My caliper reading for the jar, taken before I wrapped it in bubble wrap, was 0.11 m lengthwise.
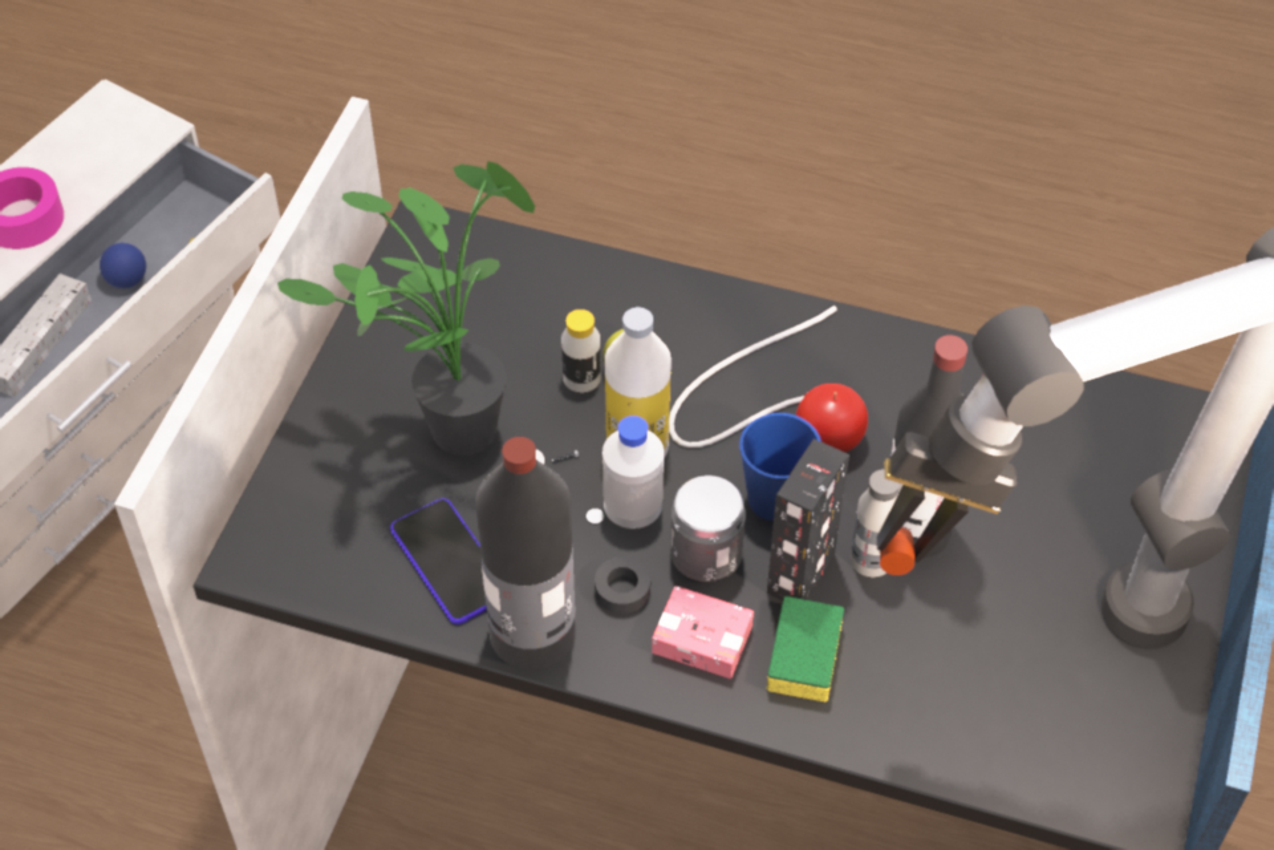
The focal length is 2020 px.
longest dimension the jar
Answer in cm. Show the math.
Actual size: about 11.0 cm (your figure)
Answer: 11.0 cm
